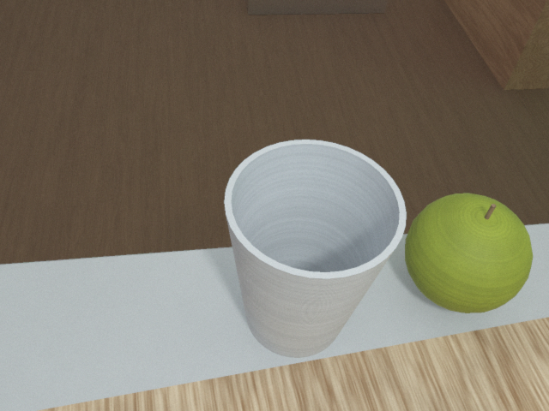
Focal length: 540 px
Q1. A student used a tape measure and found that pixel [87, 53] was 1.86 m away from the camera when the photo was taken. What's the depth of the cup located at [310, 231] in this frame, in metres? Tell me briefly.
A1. The camera is separated from the cup located at [310, 231] by 0.305 m.

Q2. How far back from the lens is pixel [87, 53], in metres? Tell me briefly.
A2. In camera coordinates, pixel [87, 53] has a depth of 1.86 m.

